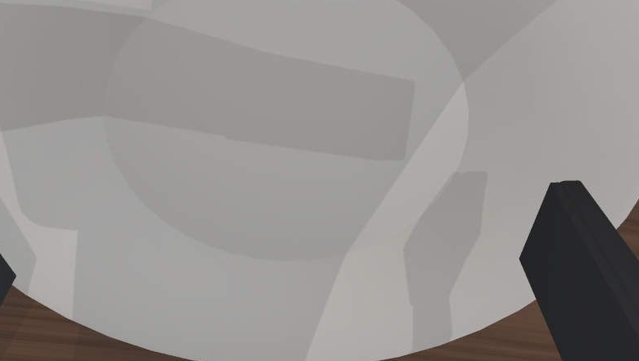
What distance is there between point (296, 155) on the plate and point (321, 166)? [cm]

0.7

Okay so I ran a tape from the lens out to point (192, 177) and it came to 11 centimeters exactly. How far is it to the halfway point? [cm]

5.5

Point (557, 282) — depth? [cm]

7.9

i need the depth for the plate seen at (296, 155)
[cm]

10.7

